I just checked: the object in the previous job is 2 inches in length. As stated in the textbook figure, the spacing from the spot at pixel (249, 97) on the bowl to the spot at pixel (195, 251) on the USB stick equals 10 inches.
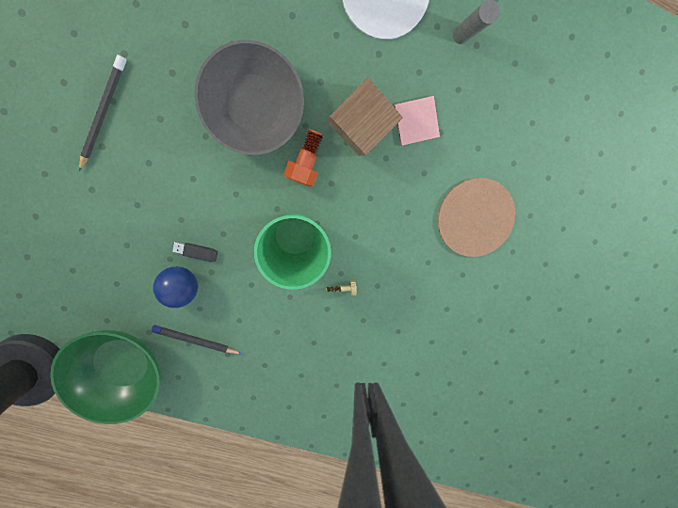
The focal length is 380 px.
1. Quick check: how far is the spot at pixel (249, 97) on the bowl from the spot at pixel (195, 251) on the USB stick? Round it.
10 inches
